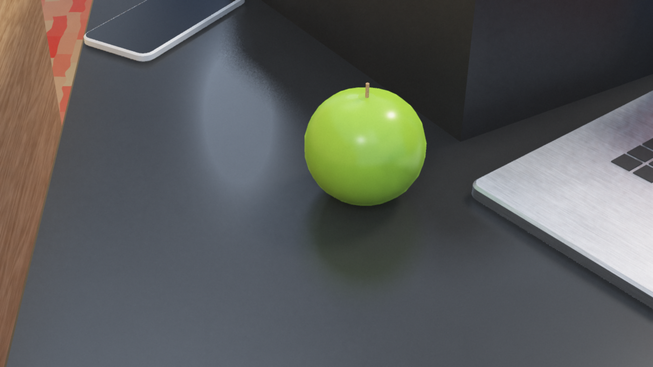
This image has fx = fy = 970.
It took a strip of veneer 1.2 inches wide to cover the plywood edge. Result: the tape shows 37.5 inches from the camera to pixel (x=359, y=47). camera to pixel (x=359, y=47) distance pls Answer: 37.5 inches.
